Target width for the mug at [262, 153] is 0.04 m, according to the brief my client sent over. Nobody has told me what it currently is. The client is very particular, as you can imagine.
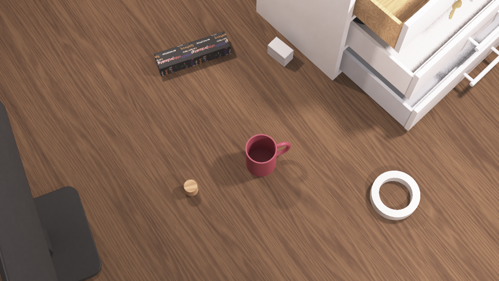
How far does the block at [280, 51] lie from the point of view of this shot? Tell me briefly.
Depth: 1.7 m.
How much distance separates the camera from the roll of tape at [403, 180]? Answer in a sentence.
I'd estimate 1.6 m.
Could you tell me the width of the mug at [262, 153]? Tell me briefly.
Maybe 0.08 m.
